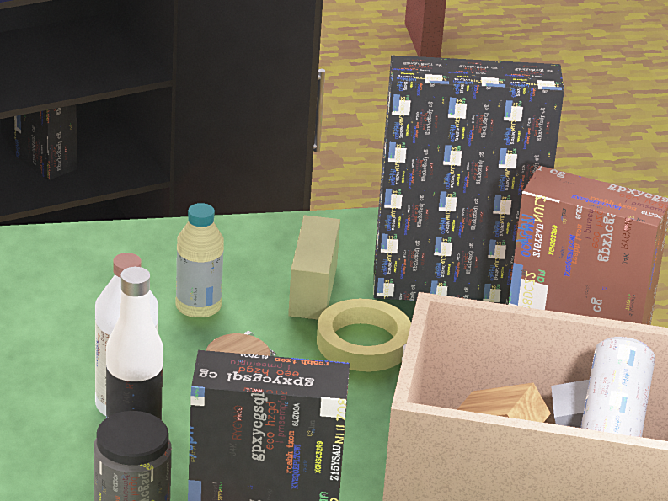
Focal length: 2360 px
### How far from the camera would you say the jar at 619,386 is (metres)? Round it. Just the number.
2.3

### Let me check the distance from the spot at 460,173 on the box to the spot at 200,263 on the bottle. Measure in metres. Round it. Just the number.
0.3

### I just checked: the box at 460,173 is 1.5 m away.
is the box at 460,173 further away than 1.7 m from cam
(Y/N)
N

